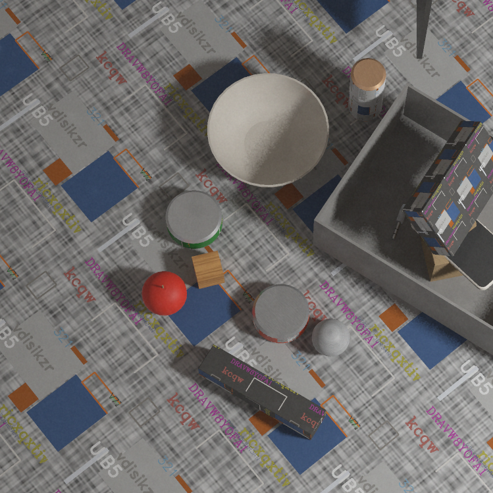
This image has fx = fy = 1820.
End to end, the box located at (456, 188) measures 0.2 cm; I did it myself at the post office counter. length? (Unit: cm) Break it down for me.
0.2 cm can't be right, so I'll go by the picture.
Distance from the camera ≈ 266.6 cm
Edge pixels: (423, 239), (490, 136)
Size in the image = sqrt((490 - 423)^2 + (239 - 136)^2) = 123 px
True size = distance from the camera * size in the image / focal length = 266.6 * 123 / 1820 = 18.0 cm
